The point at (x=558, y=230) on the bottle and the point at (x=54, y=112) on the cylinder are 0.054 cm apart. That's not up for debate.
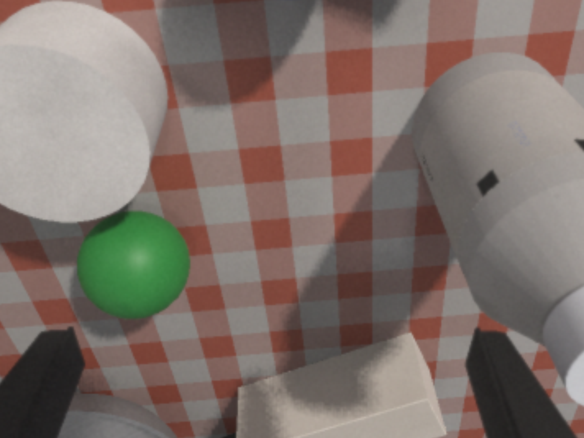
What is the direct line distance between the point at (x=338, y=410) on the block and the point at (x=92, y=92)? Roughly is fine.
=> 17 cm
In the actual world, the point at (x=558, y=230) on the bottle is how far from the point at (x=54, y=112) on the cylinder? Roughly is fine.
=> Roughly 13 cm. The 0.054 cm figure must have the wrong number or unit.
